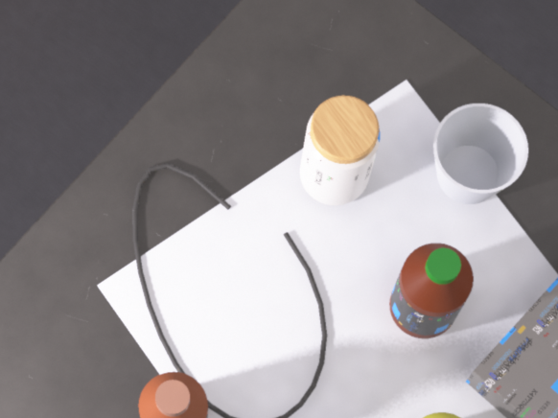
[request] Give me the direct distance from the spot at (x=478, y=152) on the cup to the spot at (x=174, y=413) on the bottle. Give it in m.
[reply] 0.43 meters
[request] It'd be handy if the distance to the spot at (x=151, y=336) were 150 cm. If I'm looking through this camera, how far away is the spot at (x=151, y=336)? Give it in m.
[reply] 1.64 meters
